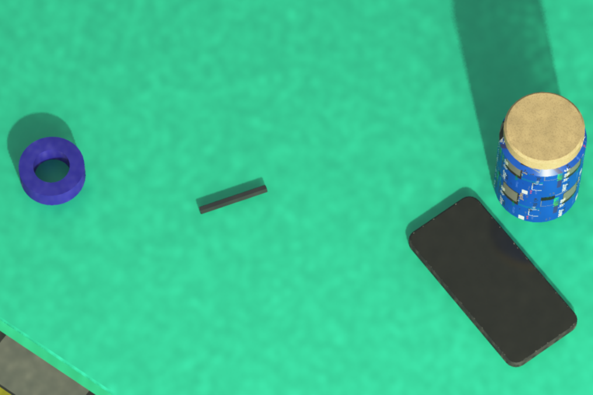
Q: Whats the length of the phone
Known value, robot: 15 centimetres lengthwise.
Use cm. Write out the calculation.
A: Real size ≈ 15.0 cm, as given
There's nothing to calculate: the length is 15.0 cm.
